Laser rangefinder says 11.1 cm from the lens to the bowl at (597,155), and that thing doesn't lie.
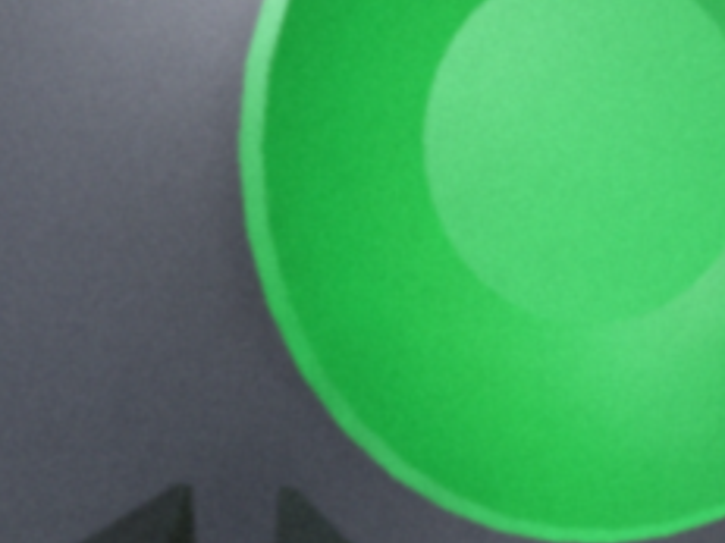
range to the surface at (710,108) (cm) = 11
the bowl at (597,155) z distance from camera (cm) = 11.1
